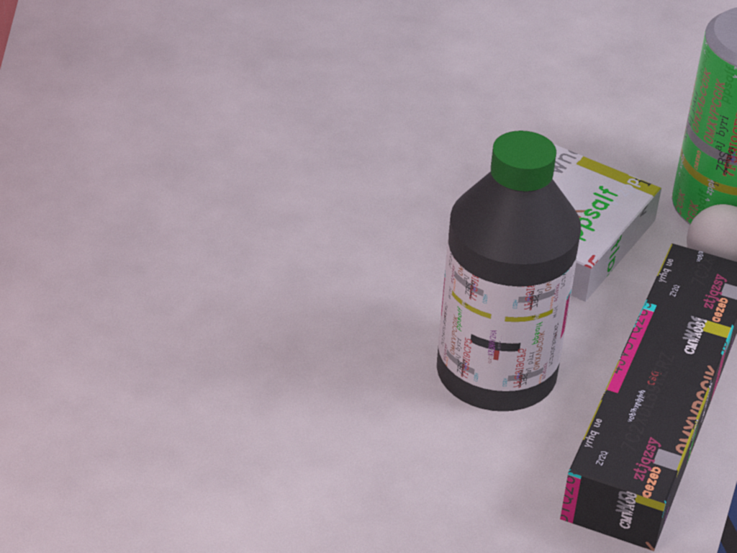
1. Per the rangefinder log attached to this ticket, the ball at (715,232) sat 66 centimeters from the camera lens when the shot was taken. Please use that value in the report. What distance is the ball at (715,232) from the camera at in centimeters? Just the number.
66
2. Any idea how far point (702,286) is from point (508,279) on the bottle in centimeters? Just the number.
10
